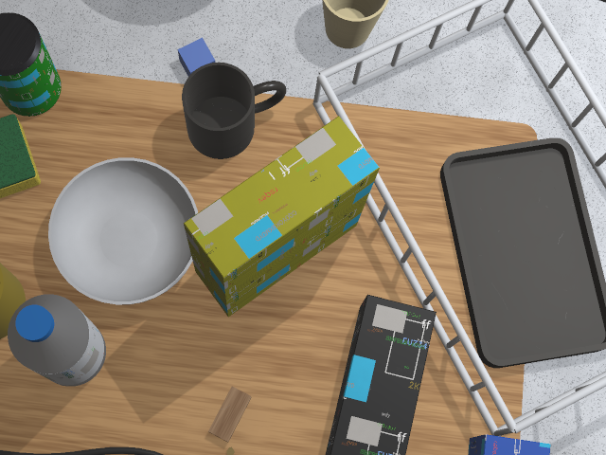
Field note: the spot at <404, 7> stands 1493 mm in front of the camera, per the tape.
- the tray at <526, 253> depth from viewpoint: 1409 mm.
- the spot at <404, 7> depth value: 1493 mm.
